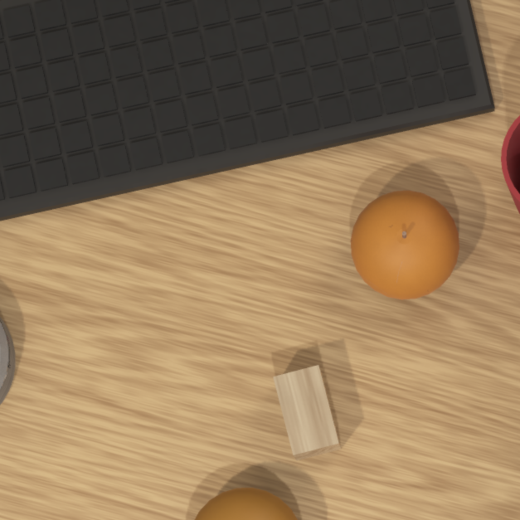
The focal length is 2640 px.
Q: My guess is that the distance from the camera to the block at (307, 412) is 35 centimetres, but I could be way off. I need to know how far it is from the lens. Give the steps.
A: Actual size ≈ 5.0 cm
Endpoints: (296, 370), (317, 455)
Size in pixels = sqrt((317 - 296)^2 + (455 - 370)^2) = 88 px
Depth = focal length * actual size / size in pixels = 2640 * 5.0 / 88 = 150.0 cm
